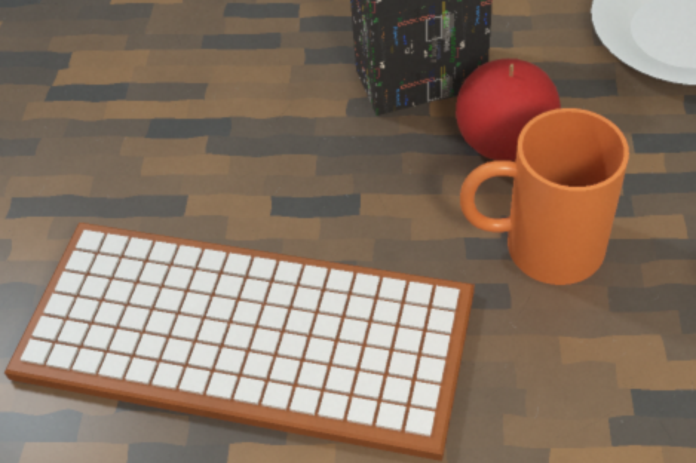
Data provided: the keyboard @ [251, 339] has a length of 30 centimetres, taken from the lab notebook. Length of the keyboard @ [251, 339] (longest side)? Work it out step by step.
Actual span = 30.0 cm (given)
So the length is 30.0 cm.
